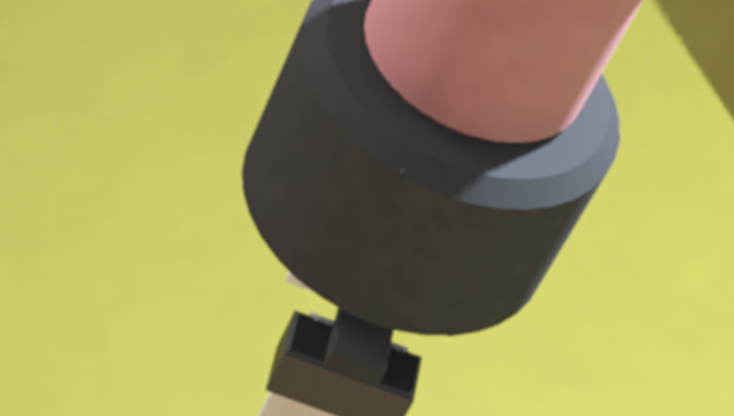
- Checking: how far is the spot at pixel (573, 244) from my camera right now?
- Approximately 164.9 centimeters.
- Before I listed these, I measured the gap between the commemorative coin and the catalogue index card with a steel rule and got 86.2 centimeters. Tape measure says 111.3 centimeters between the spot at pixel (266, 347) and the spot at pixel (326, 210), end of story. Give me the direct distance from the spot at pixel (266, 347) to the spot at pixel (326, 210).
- 111.3 centimeters.
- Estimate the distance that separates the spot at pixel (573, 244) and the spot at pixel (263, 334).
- Approximately 23.9 centimeters.
